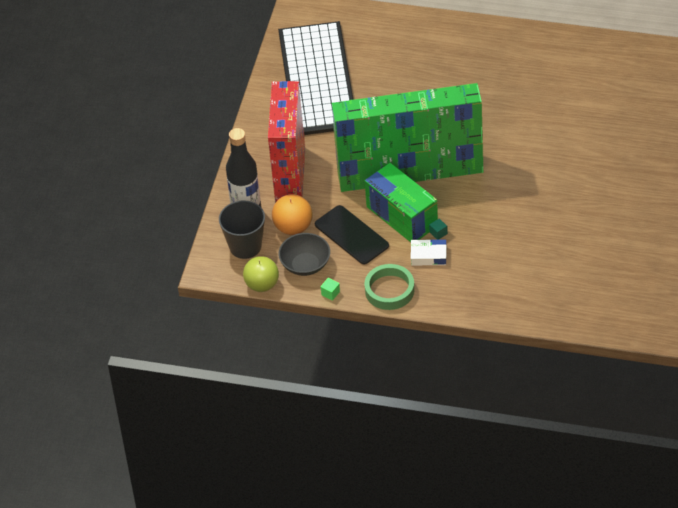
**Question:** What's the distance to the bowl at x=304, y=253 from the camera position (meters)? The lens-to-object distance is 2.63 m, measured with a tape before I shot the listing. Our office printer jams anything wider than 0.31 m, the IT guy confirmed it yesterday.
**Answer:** 2.63 m

